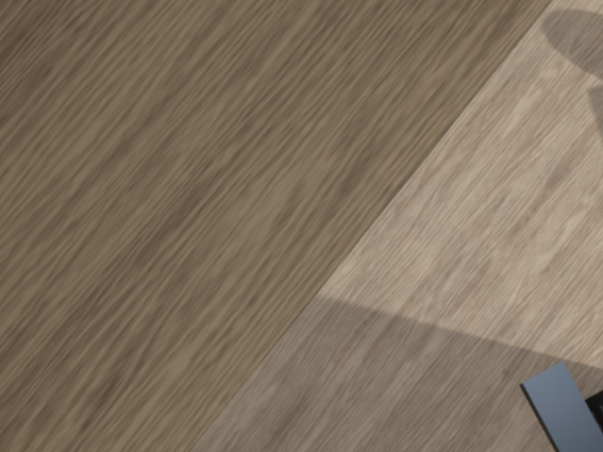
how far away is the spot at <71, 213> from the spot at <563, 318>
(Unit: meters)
1.18 m
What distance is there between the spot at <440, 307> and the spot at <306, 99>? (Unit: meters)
1.05 m
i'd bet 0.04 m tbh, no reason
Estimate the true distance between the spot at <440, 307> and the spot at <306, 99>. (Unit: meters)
1.05 m
